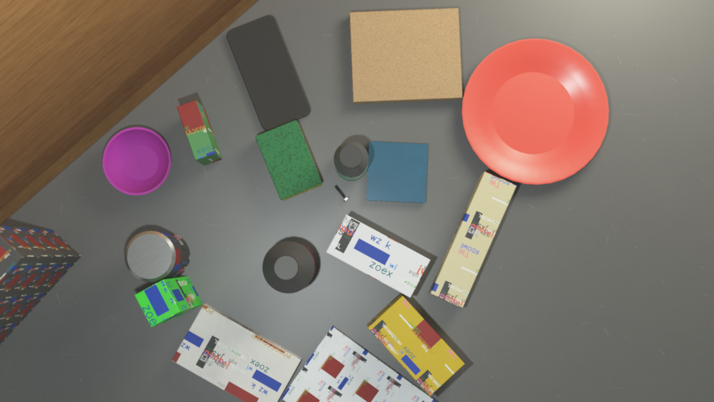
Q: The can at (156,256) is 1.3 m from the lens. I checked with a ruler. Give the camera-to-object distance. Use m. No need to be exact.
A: 1.3
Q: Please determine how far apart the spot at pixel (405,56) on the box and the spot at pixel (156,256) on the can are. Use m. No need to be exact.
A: 0.4
